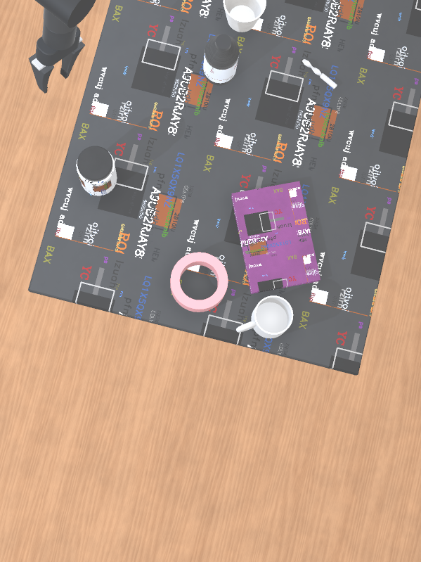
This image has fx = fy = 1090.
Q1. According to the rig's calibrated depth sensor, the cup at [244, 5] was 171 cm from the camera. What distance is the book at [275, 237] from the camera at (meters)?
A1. 1.65

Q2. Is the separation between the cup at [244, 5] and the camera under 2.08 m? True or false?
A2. true

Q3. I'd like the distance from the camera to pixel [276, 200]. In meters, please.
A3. 1.65

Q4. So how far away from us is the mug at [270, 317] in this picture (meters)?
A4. 1.64

